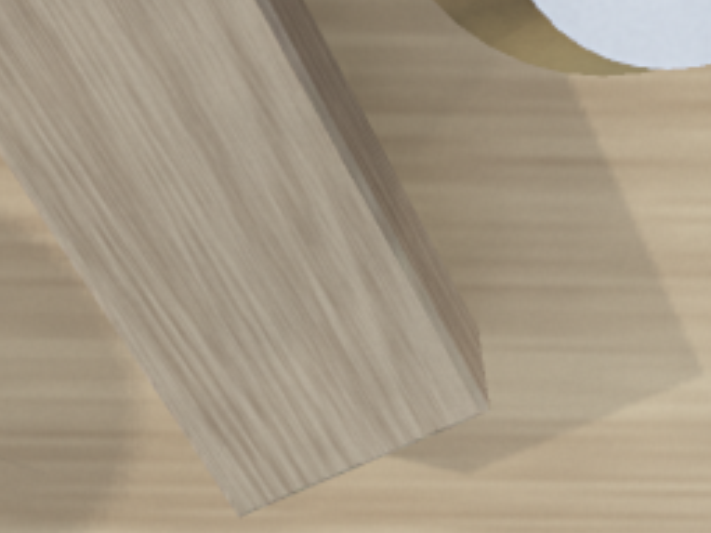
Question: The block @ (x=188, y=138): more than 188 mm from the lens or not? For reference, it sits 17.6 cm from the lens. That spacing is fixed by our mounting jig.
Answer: nope

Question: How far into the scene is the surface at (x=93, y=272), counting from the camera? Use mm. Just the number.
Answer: 185

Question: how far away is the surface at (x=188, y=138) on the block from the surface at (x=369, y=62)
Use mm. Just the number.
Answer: 36

